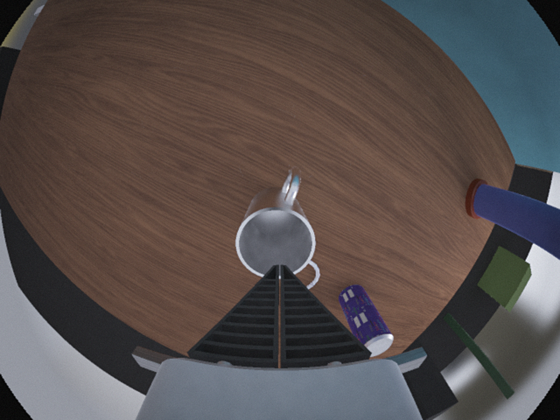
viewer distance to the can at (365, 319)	0.25 m.
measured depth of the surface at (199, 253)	0.311 m.
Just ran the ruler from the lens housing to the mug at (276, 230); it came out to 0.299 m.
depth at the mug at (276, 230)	0.299 m.
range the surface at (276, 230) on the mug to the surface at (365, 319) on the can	0.193 m.
